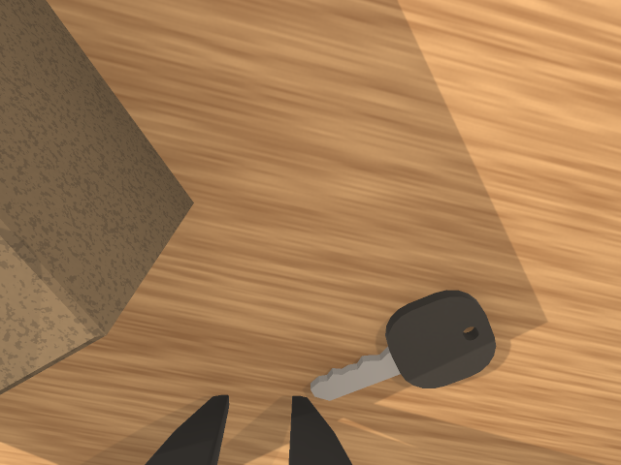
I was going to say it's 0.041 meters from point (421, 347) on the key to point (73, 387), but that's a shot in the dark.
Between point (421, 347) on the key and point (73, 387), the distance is 0.092 meters.
